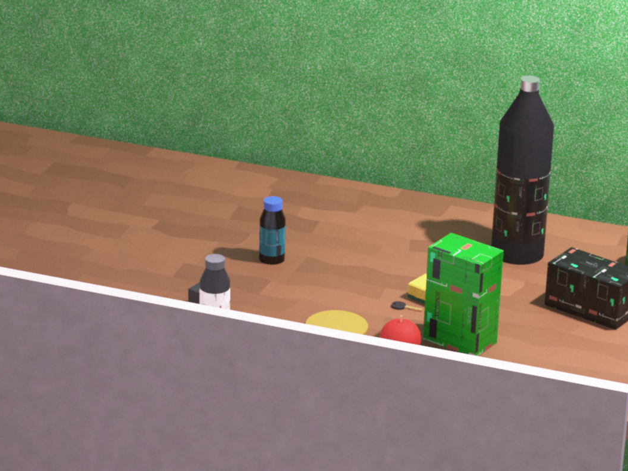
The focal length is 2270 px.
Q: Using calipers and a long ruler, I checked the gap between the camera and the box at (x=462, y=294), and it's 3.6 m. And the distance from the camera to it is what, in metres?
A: 3.6
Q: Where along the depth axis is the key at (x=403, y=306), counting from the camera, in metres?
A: 3.78
